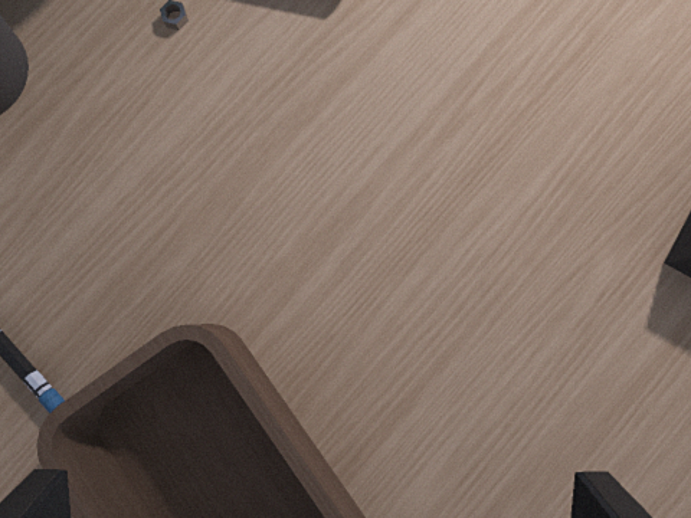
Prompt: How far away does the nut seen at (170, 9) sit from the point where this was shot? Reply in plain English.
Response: Estimated at 311 millimeters.

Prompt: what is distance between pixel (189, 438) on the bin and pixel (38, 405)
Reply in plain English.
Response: Just about 82 millimeters.

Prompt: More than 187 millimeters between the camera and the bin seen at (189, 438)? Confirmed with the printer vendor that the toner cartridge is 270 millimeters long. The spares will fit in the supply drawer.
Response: yep

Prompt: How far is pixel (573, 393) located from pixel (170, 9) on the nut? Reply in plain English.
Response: approx 299 millimeters

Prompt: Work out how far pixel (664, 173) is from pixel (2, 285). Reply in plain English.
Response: roughly 359 millimeters

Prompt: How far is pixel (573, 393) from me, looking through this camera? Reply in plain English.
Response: Its depth is about 295 millimeters.

